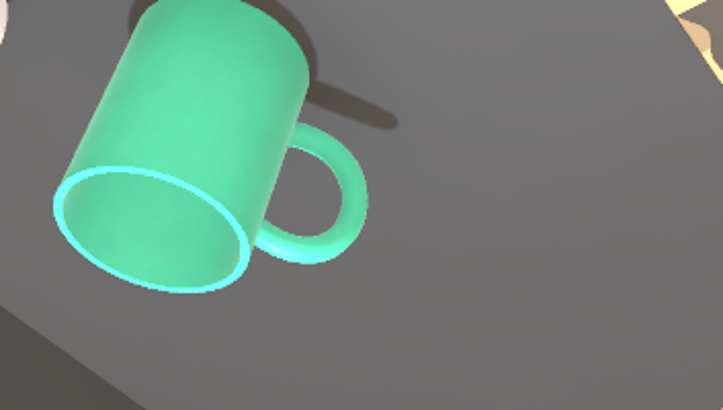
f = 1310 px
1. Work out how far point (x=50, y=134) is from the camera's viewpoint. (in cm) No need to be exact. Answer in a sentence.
Point (x=50, y=134) sits about 59 centimeters away.
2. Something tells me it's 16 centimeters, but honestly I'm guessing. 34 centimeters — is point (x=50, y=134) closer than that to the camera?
no
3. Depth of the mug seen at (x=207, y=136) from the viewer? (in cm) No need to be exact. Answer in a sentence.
It's 46 centimeters away.
